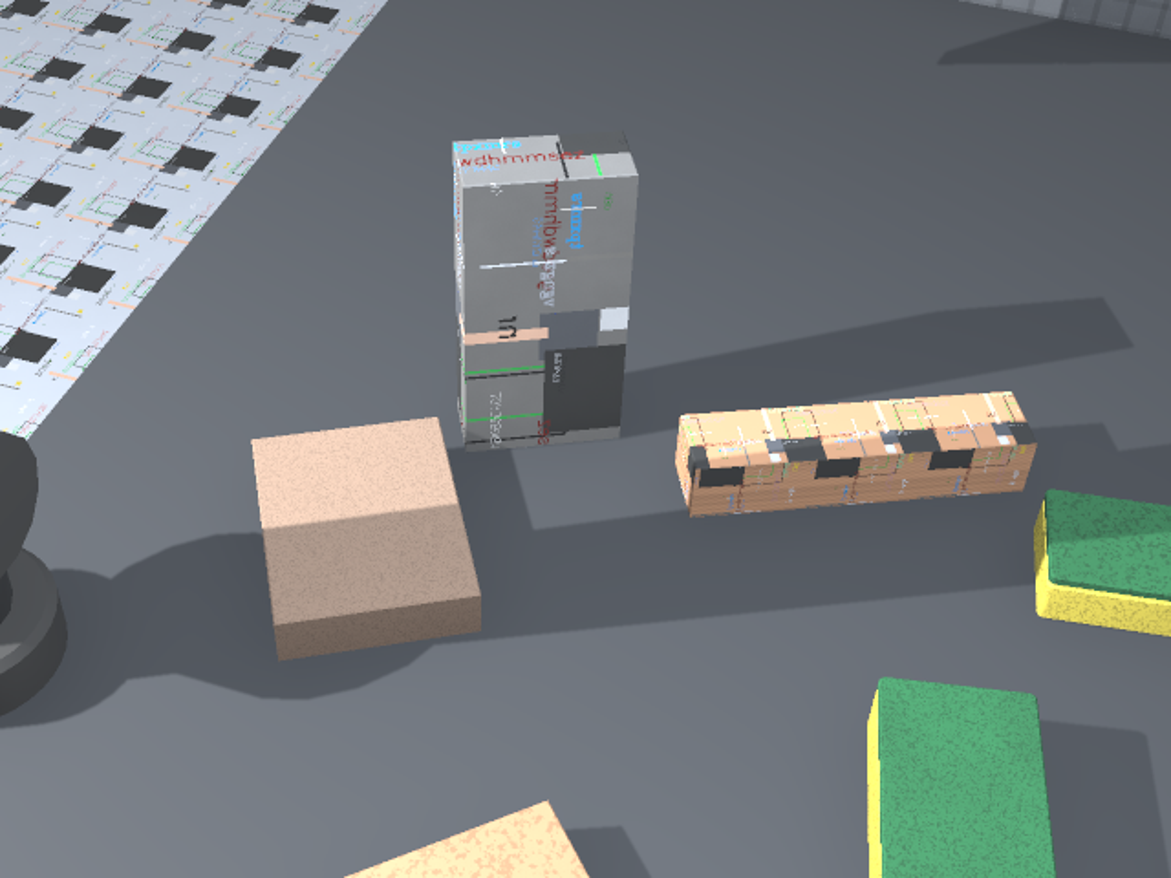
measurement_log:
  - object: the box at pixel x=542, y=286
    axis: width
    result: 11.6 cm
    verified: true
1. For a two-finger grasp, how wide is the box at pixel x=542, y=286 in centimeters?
11.6 cm
